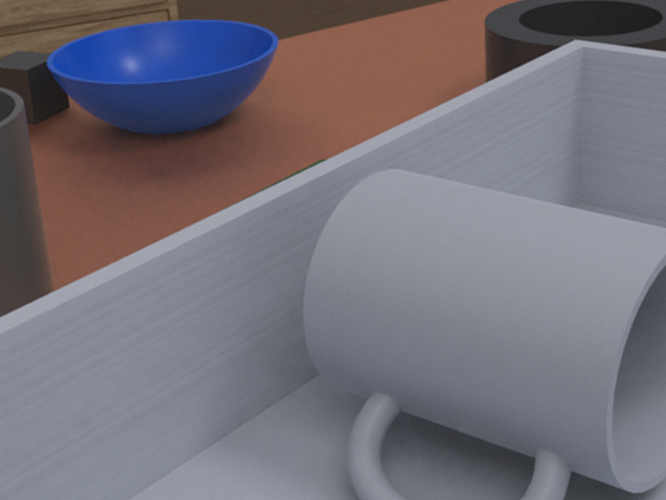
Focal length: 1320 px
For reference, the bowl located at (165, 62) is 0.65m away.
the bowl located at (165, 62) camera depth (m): 0.65
